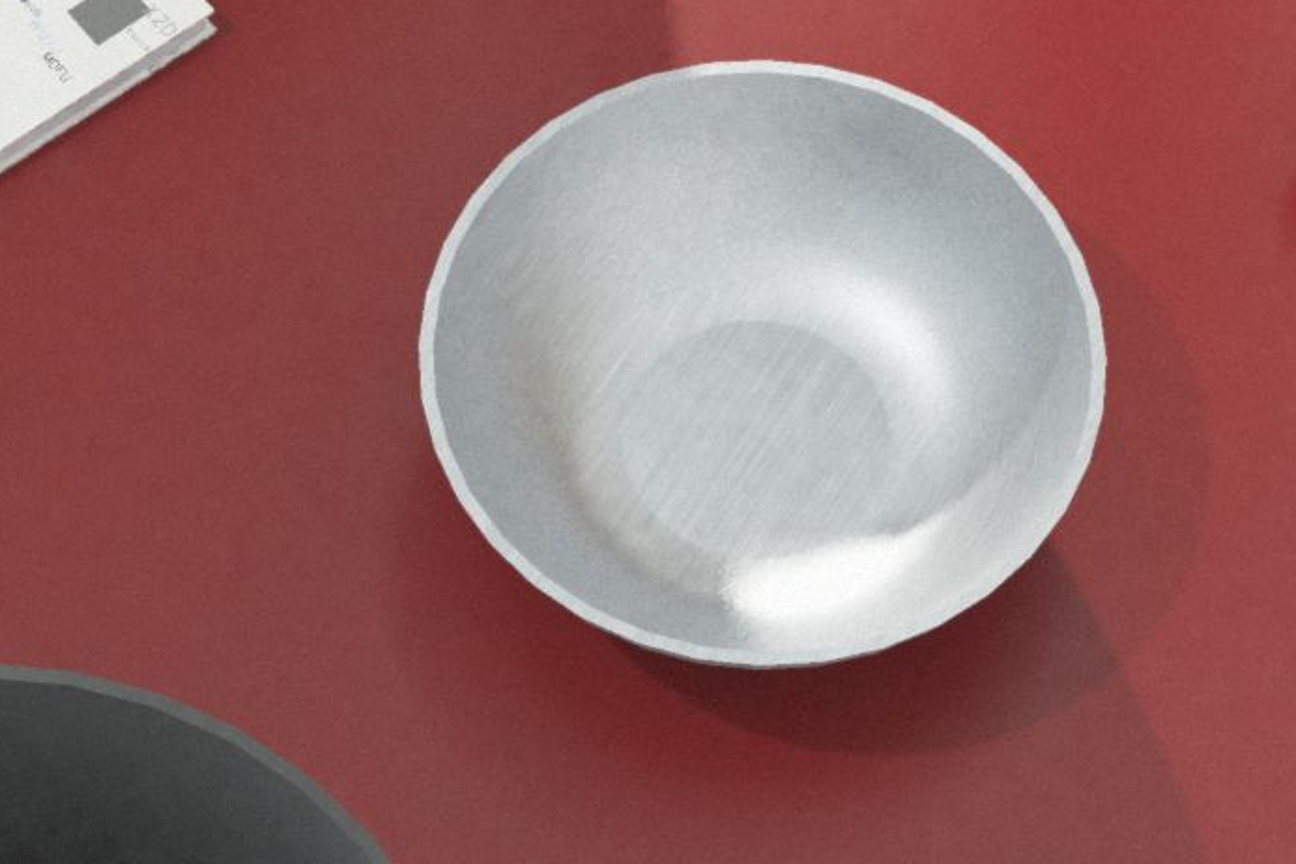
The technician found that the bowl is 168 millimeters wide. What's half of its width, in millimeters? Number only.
84
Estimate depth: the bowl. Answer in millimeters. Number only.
1160
